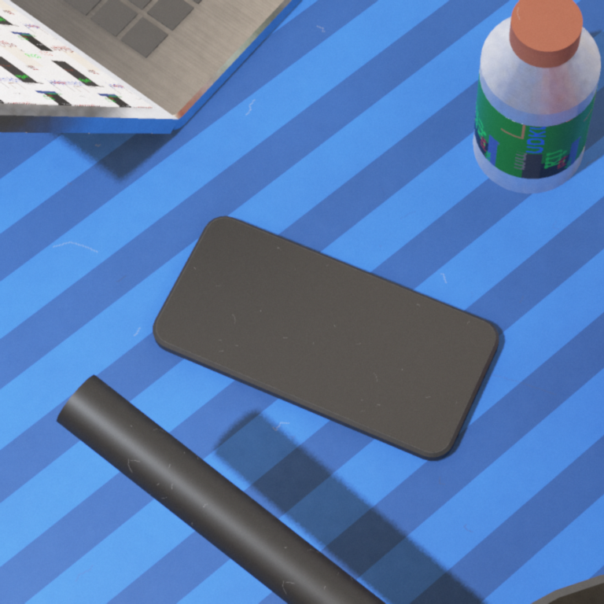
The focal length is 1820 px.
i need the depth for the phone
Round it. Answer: about 81 centimeters
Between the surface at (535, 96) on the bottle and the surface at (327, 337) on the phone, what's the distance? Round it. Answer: about 14 centimeters
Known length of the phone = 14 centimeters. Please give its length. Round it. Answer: 14 centimeters
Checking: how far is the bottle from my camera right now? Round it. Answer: about 75 centimeters
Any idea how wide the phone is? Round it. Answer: about 7 centimeters
